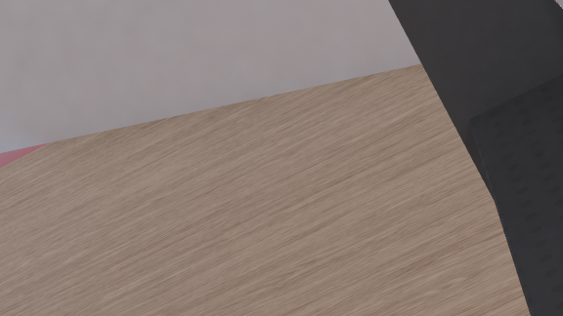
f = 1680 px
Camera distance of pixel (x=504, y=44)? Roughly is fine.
112 cm

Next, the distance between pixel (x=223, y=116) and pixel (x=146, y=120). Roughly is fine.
36 cm

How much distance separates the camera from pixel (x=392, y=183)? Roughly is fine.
349 cm

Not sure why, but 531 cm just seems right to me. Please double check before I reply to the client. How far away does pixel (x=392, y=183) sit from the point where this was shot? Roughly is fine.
349 cm

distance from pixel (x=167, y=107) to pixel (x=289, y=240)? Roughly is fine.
120 cm

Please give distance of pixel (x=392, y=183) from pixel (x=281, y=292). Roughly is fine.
36 cm

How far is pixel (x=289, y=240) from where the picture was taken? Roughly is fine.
350 cm

